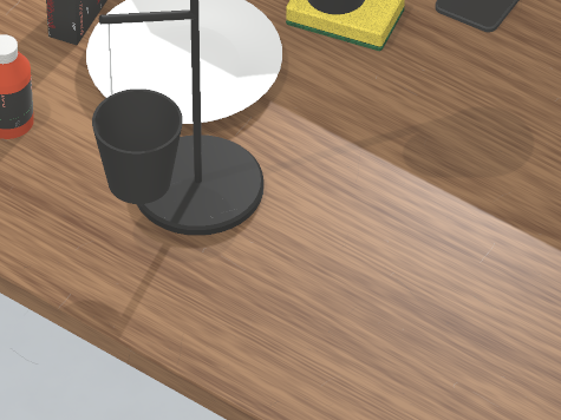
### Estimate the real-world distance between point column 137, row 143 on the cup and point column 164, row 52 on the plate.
It's about 0.26 m.

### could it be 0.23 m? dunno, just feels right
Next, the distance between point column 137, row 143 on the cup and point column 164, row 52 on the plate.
About 0.26 m apart.

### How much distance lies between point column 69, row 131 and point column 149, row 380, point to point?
About 0.77 m.

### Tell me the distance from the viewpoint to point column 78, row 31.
Somewhere near 4.08 m.

